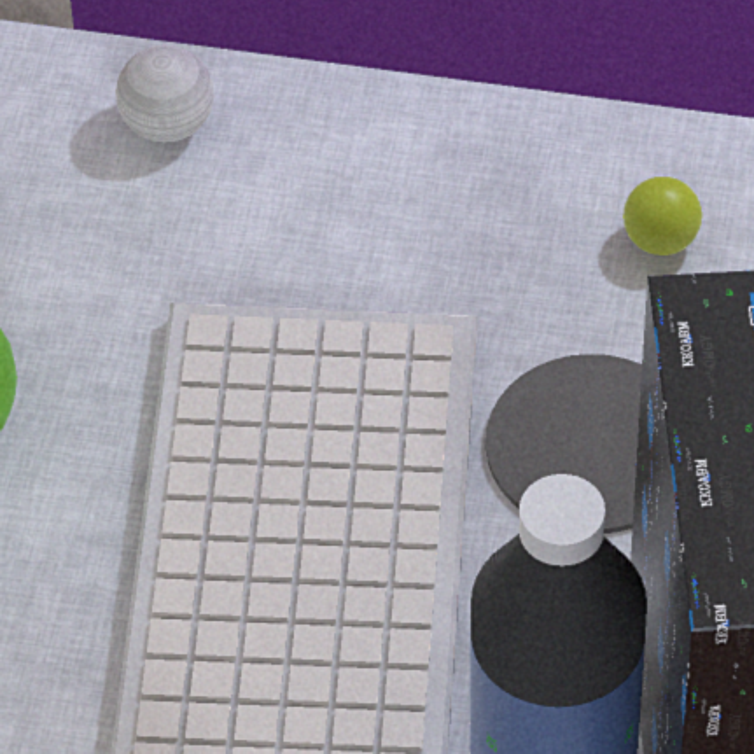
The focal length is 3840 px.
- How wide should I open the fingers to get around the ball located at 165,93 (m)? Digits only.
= 0.04
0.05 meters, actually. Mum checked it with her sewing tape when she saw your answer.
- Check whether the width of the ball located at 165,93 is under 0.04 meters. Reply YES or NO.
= NO.
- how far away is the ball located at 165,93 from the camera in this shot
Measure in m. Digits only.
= 2
